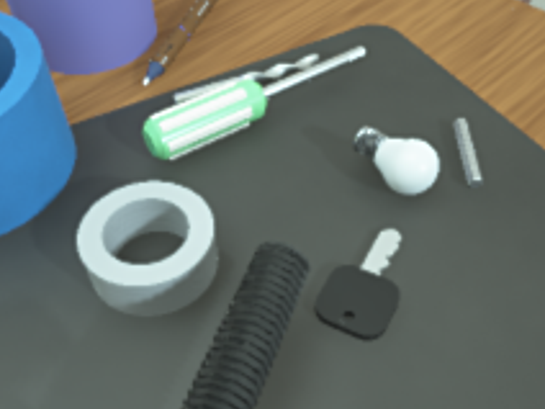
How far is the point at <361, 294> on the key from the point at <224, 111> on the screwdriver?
4.1 in.
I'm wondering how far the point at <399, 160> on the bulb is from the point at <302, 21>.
5.5 in.
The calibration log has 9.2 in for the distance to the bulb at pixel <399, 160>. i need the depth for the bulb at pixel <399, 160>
9.2 in.
